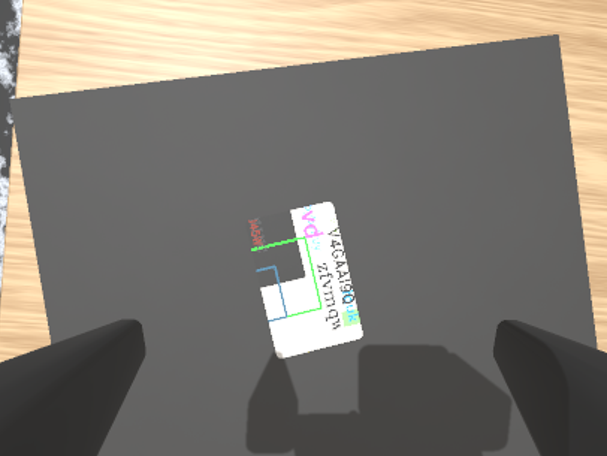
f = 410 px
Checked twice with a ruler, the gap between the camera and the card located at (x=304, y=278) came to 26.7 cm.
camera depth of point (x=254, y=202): 26.7 cm
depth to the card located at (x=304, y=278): 26.7 cm
